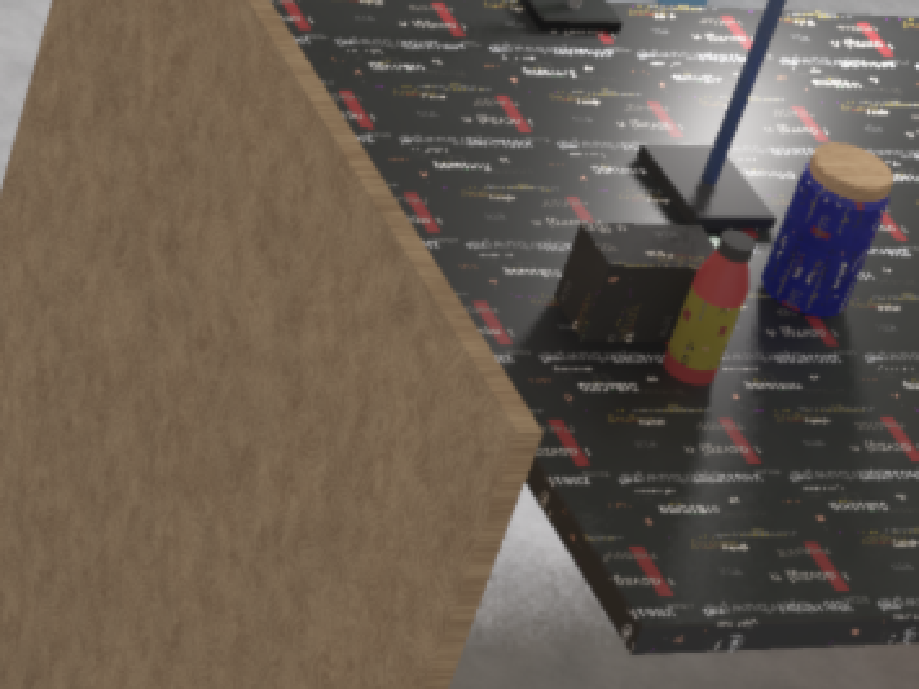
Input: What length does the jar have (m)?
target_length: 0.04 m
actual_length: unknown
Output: 0.15 m
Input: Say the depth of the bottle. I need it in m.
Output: 3.23 m
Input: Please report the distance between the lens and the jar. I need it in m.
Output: 3.36 m
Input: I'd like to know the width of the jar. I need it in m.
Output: 0.08 m
